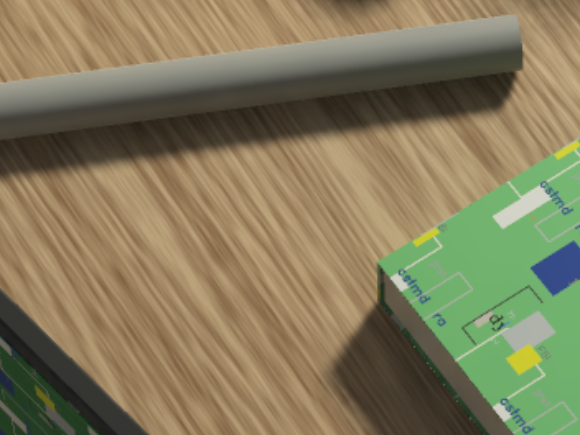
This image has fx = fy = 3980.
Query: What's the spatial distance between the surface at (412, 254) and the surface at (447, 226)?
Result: roughly 0.02 m
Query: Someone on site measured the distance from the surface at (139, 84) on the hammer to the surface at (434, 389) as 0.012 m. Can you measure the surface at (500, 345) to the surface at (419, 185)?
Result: roughly 0.11 m
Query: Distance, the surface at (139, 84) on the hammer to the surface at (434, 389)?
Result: It looks closer to 0.19 m, so I'd double-check that 0.012 m.
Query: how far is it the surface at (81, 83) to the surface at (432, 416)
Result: roughly 0.21 m
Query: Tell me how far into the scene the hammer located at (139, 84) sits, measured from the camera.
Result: roughly 1.74 m
